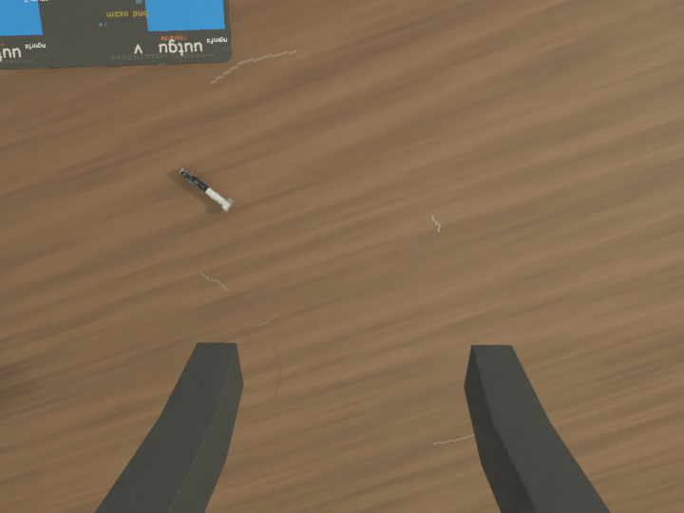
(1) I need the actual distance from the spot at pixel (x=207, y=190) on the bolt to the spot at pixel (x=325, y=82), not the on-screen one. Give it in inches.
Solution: 2.3
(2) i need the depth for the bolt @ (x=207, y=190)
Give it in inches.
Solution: 7.3
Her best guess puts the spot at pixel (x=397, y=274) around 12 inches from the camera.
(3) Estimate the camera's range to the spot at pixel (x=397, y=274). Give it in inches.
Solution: 7.8
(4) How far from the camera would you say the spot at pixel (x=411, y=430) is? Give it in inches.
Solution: 8.3
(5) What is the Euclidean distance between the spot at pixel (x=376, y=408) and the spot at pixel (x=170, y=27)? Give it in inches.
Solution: 6.4
